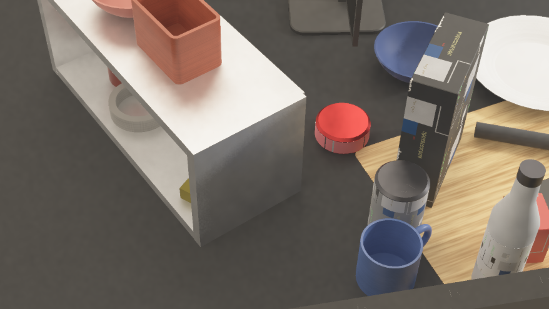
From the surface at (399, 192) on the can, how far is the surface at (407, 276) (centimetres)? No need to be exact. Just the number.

11

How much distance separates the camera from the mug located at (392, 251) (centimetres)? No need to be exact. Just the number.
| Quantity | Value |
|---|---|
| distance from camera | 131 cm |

131

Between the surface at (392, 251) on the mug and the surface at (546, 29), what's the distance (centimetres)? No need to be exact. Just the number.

60

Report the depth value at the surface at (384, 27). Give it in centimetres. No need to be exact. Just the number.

167

